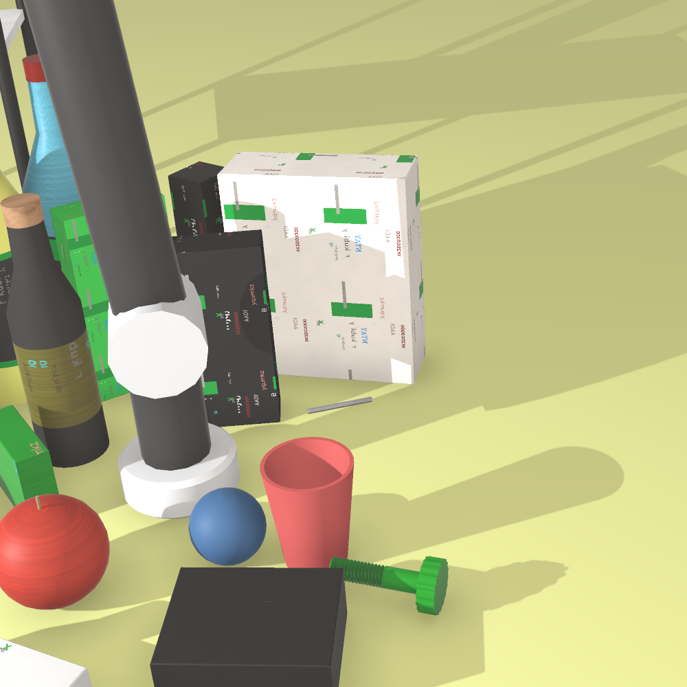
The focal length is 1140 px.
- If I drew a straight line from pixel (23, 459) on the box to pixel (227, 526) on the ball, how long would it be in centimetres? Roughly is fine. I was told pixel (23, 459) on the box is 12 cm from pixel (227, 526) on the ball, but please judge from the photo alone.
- 17 cm.
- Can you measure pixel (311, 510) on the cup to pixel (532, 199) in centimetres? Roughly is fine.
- 74 cm.
